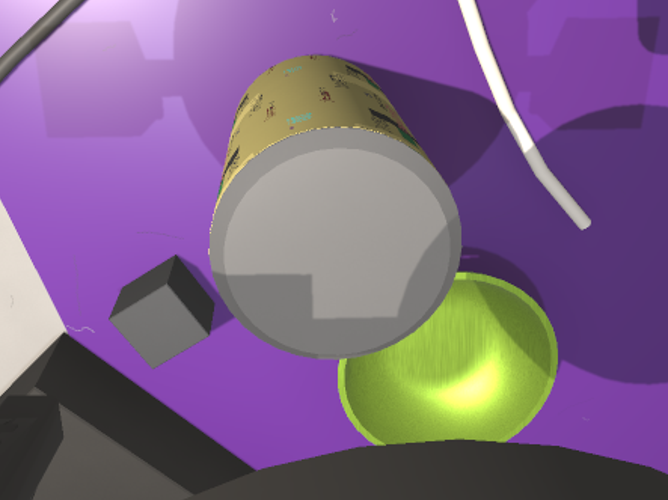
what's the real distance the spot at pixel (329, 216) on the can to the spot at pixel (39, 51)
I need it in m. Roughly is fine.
~0.16 metres
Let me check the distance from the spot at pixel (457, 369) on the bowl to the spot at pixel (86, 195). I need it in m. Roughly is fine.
~0.19 metres
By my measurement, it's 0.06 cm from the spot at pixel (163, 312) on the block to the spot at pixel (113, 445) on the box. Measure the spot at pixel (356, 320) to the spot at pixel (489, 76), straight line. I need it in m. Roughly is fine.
~0.14 metres
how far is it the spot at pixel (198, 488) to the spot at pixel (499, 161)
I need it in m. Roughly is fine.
~0.19 metres
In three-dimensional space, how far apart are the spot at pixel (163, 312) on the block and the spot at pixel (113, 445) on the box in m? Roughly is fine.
I think there's been a mix-up: it looks like 0.06 metres, not 0.06 cm.
